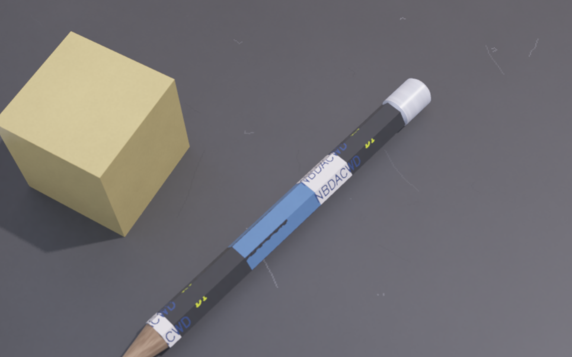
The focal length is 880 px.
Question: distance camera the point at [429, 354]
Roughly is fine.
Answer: 26 centimeters

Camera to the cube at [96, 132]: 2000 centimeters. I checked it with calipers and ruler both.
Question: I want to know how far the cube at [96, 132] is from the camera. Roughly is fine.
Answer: About 25 centimeters, going by the photo. Is 2000 centimeters a typo?

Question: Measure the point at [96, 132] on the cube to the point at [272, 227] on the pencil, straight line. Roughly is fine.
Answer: 6 centimeters

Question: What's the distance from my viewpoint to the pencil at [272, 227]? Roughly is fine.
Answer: 26 centimeters

